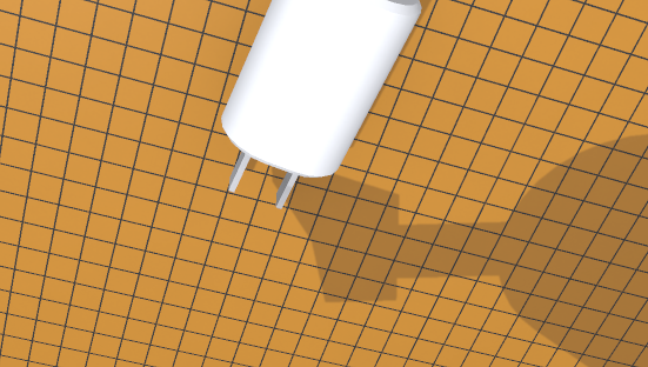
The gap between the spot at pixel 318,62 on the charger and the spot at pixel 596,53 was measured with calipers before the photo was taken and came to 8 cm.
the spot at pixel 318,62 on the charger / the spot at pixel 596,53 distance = 8 cm
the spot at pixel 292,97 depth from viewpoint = 23 cm
